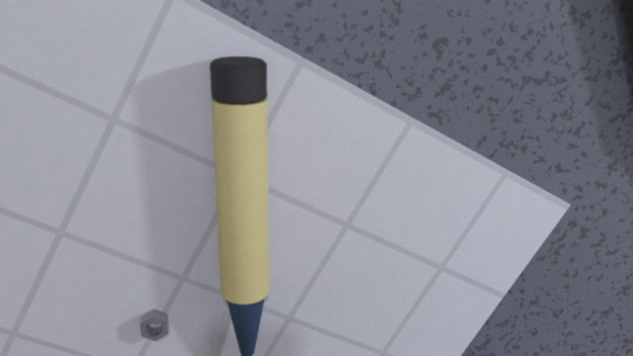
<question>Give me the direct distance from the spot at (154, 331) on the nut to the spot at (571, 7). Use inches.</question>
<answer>7.5</answer>
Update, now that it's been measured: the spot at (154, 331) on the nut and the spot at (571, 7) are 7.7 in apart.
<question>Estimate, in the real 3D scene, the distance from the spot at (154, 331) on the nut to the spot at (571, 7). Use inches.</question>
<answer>7.7</answer>
